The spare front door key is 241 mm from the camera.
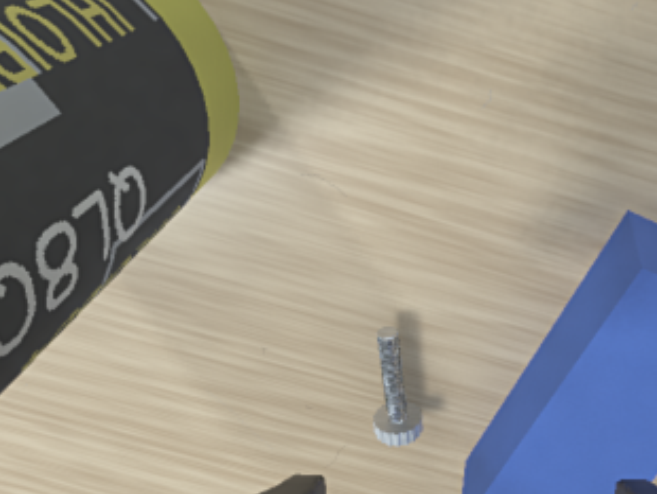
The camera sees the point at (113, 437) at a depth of 203 mm.
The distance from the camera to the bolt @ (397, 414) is 163 mm.
